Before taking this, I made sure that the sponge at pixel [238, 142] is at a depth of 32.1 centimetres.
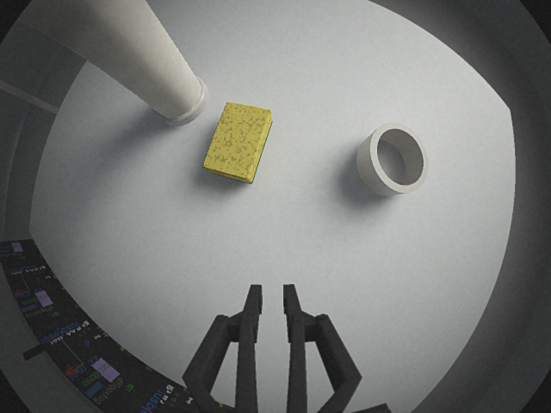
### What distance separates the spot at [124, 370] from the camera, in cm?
31.9 centimetres

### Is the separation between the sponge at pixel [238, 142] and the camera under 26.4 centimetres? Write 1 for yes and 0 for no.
0

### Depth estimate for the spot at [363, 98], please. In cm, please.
36.6 centimetres

